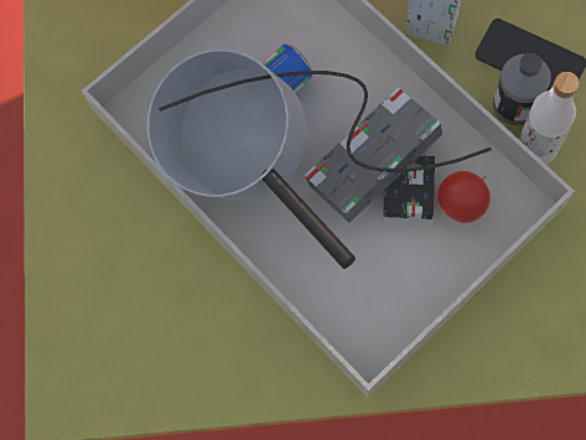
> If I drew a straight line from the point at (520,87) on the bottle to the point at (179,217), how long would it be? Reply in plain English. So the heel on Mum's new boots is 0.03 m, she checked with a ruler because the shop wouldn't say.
The 3D distance between the point at (520,87) on the bottle and the point at (179,217) comes to 0.53 m.
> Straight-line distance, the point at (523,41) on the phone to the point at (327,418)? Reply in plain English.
From the point at (523,41) on the phone to the point at (327,418) it is 0.64 m.
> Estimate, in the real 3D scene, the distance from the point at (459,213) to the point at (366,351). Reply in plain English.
Taking depth into account, the point at (459,213) and the point at (366,351) are 0.23 m apart.
